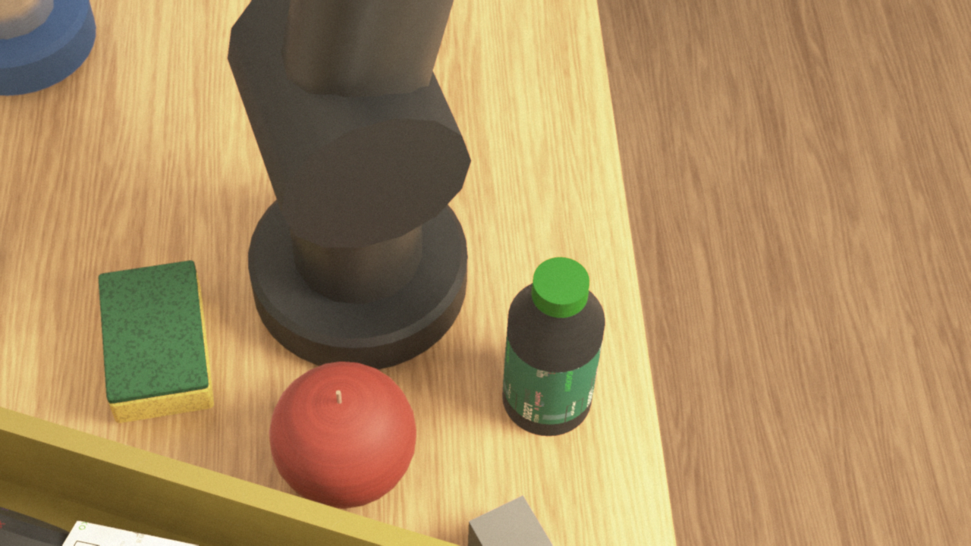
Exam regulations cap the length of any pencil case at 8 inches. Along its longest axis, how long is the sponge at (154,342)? 3.6 inches
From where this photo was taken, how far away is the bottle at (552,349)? 30.9 inches
